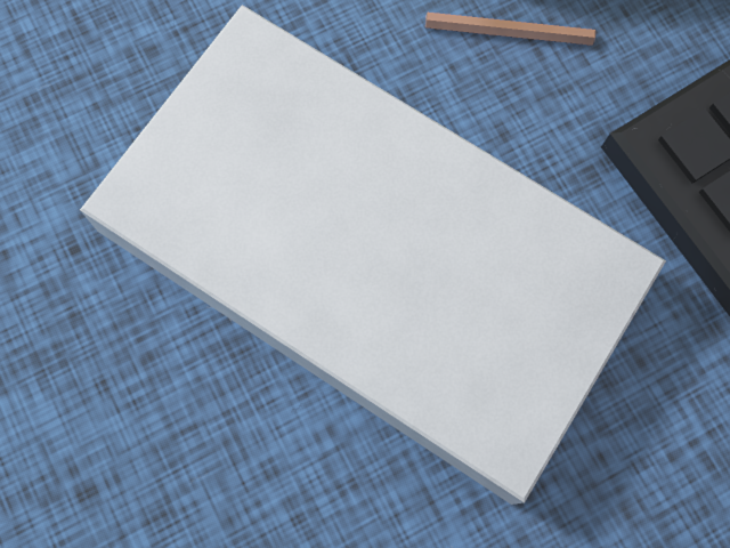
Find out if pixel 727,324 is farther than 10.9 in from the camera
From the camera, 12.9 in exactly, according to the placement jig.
yes

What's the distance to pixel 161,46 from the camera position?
about 13.9 in

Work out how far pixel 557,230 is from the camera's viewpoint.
about 12.2 in

